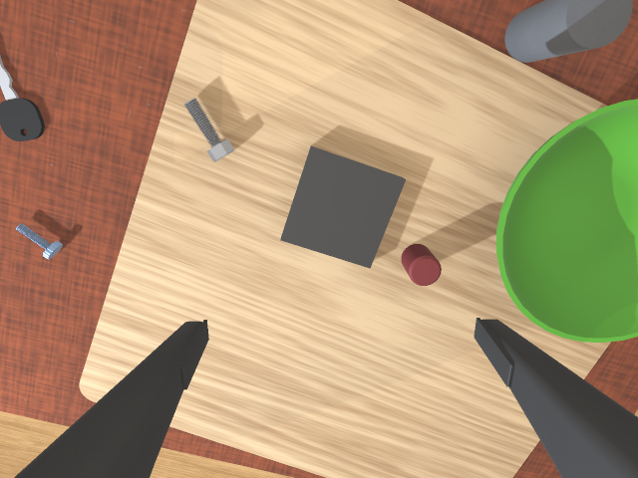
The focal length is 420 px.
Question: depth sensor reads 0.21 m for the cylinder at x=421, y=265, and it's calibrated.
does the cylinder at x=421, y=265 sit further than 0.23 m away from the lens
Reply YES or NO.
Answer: NO.

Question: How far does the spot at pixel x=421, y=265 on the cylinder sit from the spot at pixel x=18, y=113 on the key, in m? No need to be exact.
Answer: 0.21

